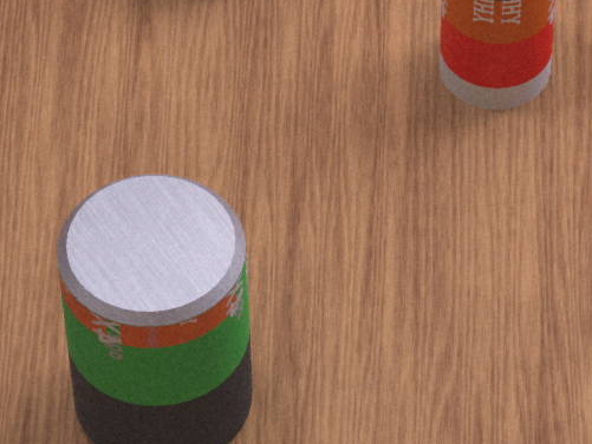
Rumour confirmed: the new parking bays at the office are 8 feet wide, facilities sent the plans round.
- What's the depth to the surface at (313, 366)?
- 5 feet
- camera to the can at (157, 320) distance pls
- 4 feet
